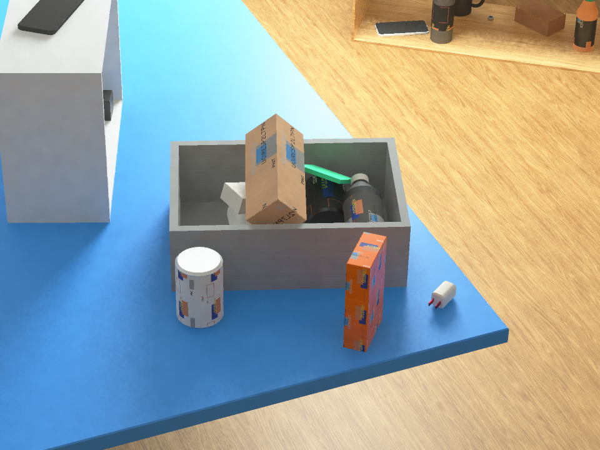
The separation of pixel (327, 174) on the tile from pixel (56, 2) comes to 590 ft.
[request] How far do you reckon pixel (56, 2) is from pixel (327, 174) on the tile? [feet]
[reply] About 2 ft, going by the photo. Is 590 ft a typo?
